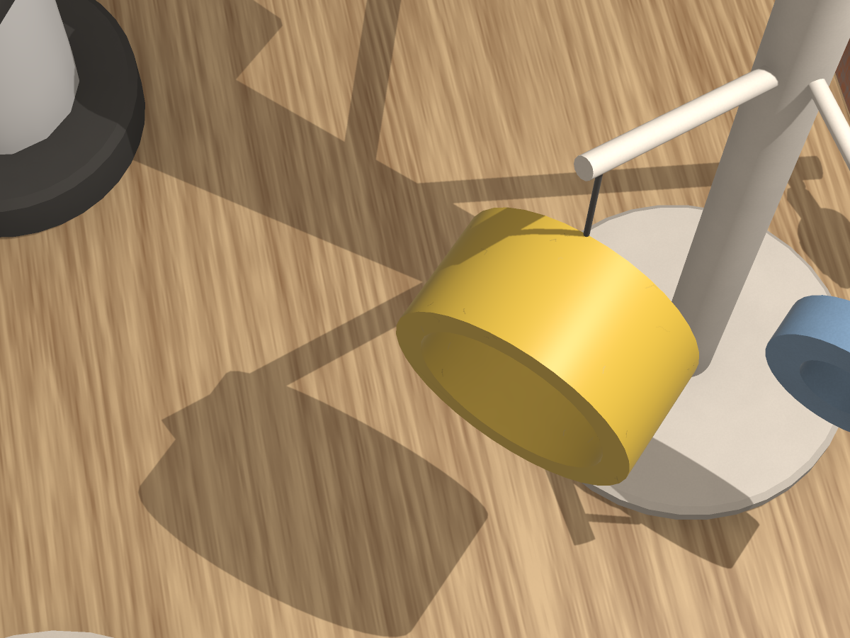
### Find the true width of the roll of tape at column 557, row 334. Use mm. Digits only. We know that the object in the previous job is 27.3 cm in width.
94

